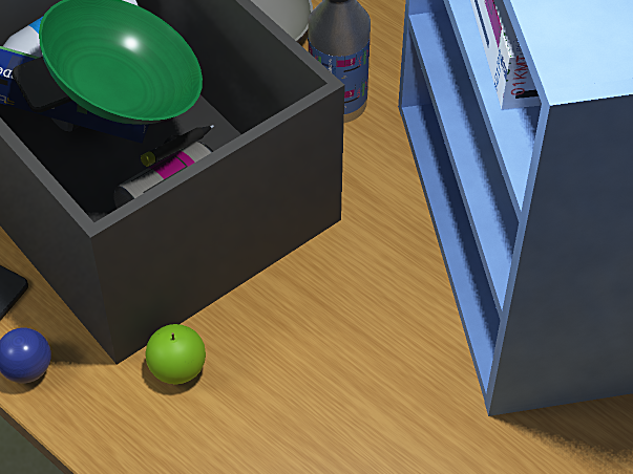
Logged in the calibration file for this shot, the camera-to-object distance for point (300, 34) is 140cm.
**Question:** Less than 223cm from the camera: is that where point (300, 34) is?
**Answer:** Yes.

